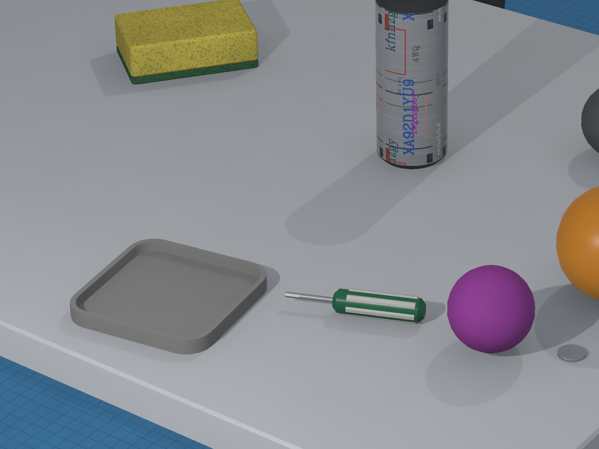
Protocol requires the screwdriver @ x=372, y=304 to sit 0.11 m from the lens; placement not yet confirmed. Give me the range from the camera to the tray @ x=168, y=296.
approximately 1.5 m

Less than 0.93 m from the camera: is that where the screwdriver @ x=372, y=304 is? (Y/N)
N

